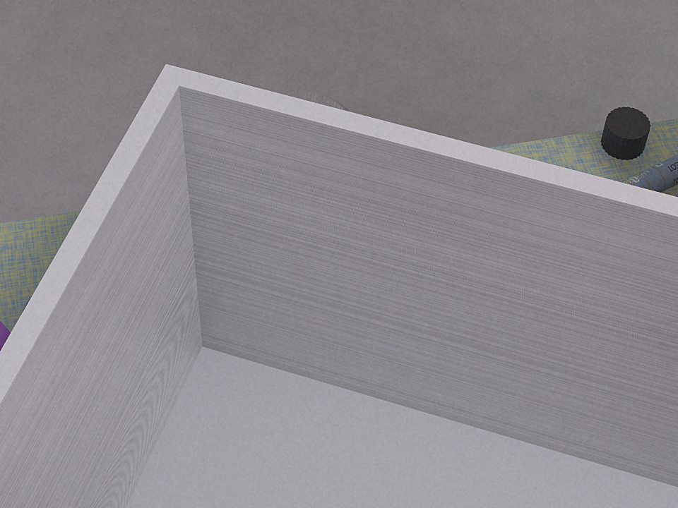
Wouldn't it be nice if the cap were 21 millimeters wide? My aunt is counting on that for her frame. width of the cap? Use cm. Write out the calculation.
Distance ≈ 93.3 cm
Edge pixels: (604, 128), (646, 138)
Size in the image = √((646 − 604)² + (138 − 128)²) = 43 px
Focal length ≈ 1440 px
Real size = distance × size in the image / focal length = 93.3 × 43 / 1440 = 2.8 cm
